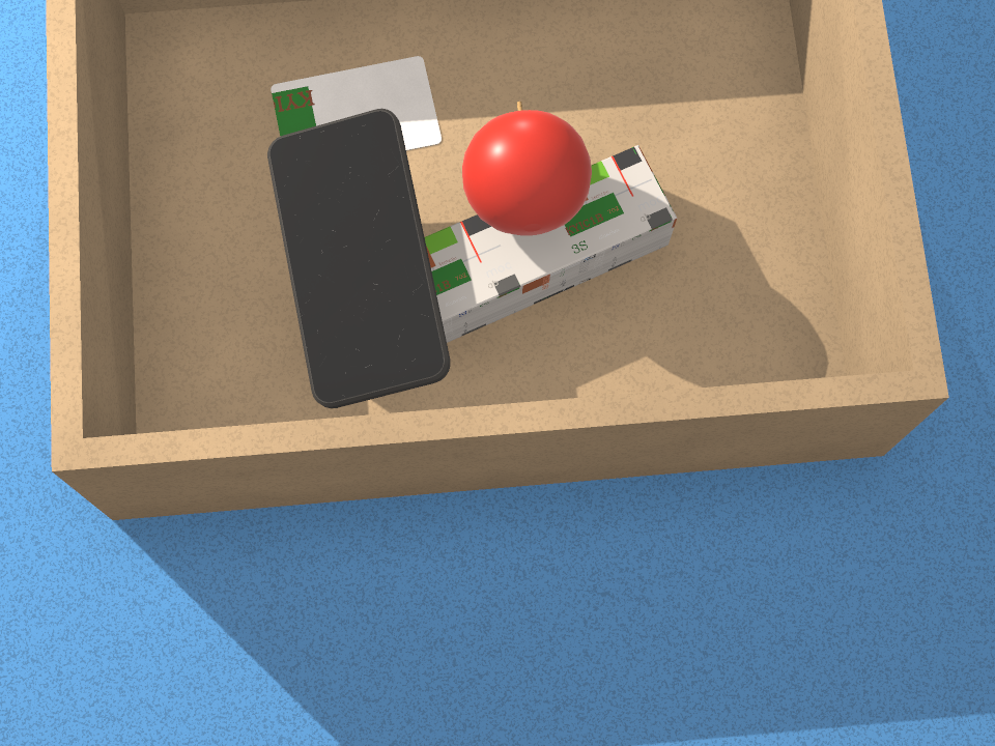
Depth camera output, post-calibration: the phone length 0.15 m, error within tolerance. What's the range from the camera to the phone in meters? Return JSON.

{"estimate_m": 0.814}

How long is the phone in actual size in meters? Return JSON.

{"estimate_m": 0.15}

